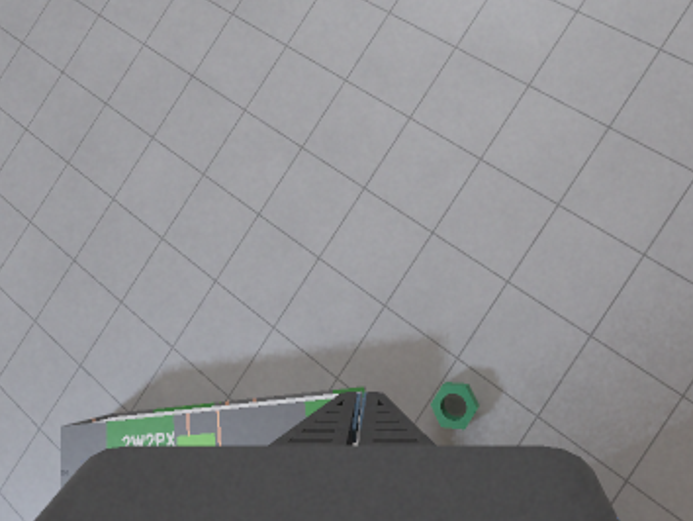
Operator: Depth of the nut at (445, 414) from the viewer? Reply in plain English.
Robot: The nut at (445, 414) has a depth from the camera of 10.4 in.
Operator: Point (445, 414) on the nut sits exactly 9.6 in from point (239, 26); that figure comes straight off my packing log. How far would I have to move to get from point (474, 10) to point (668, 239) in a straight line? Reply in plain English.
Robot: A string stretched from point (474, 10) to point (668, 239) would measure 5.9 in.
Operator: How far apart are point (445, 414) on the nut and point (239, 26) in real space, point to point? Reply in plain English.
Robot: In the real scene, point (445, 414) on the nut and point (239, 26) are separated by 9.6 in, point to point.
